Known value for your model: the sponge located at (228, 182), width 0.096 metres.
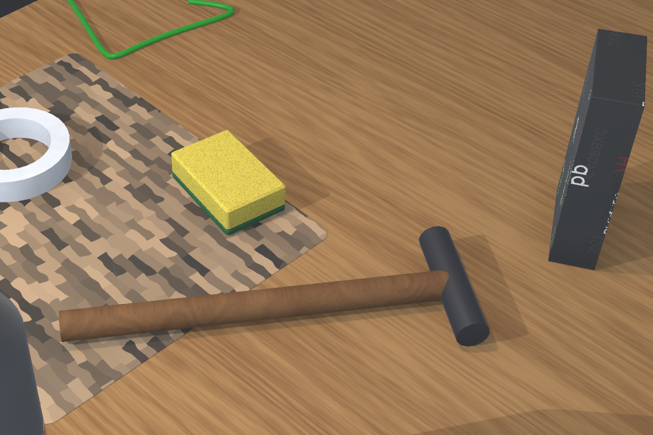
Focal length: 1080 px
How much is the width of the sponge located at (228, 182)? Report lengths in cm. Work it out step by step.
True span ≈ 9.6 cm (from the question)
Answer: 9.6 cm
